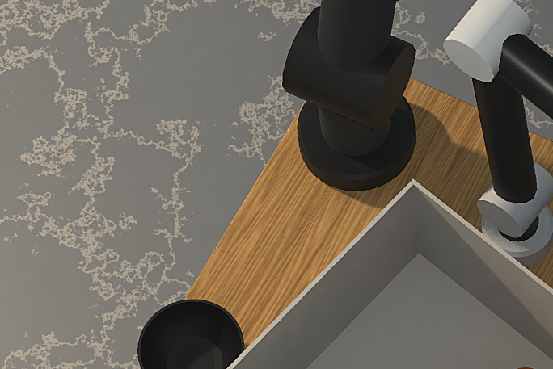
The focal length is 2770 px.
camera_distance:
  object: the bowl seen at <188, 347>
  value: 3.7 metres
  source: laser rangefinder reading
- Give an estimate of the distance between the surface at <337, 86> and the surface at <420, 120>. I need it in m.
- I get 0.28 metres.
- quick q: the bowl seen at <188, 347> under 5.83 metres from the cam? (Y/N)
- Y
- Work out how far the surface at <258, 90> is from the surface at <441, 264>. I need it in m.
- It comes to 1.25 metres.
